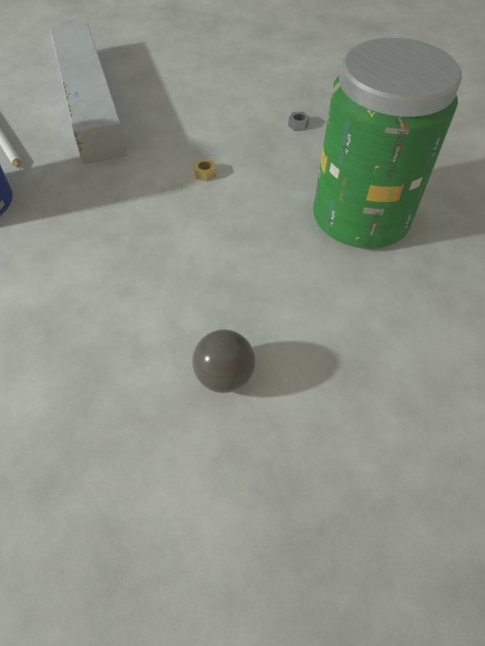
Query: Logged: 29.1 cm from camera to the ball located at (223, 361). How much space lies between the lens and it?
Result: 29.1 cm
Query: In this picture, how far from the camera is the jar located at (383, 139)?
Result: about 30.5 cm
